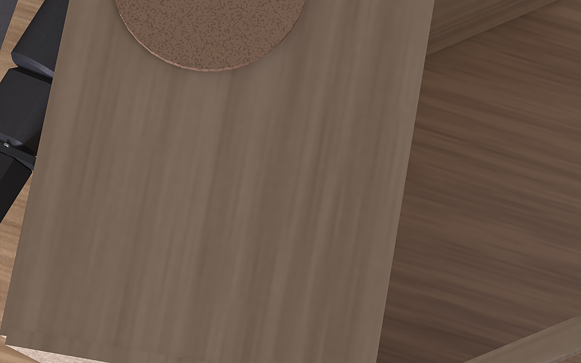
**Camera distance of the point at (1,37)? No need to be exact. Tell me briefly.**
Roughly 195 centimetres from the viewpoint.

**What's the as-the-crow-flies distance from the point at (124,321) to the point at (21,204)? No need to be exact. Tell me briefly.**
About 47 centimetres, straight-line.

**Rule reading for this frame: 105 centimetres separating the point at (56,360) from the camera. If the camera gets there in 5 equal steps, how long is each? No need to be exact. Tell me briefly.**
That comes to 21 centimetres.

